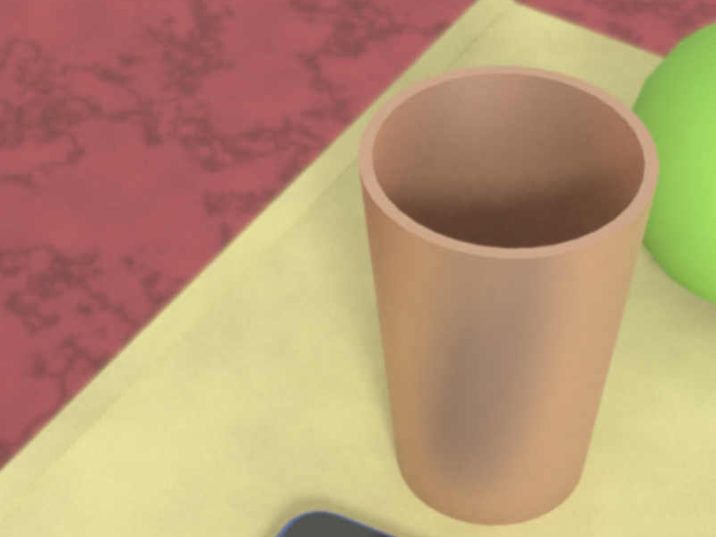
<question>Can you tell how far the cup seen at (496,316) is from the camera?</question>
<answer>approx. 0.512 m</answer>
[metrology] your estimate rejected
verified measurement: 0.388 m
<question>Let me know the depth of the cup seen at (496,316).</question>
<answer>0.388 m</answer>
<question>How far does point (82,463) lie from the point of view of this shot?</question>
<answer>approx. 0.442 m</answer>
